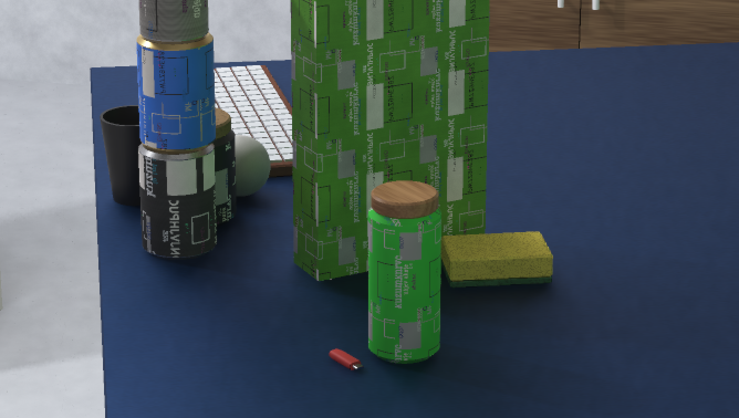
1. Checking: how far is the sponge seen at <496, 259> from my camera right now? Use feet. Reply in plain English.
Relative to the camera, the sponge seen at <496, 259> sits at a depth of 7.2 feet.
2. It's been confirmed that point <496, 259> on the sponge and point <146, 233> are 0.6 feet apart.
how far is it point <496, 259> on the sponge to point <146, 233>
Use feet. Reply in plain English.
The vector from point <496, 259> on the sponge to point <146, 233> has a length of 0.6 feet.
